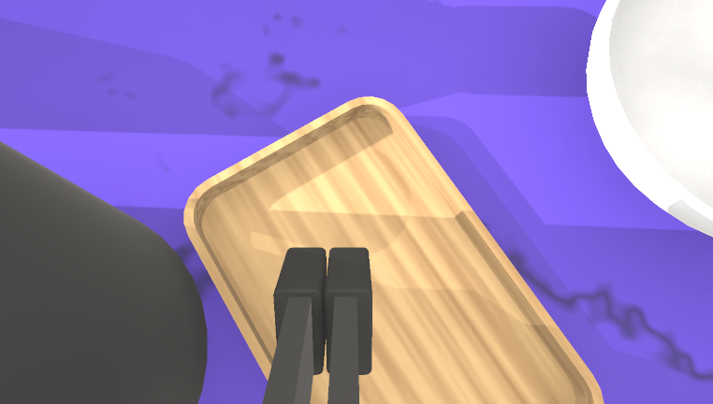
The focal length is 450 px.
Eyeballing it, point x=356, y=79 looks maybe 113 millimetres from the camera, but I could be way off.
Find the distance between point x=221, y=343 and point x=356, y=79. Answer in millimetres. 93 millimetres
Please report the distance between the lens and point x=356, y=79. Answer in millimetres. 150 millimetres
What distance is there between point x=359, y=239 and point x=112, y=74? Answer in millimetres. 98 millimetres
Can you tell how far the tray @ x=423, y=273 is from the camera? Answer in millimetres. 131 millimetres
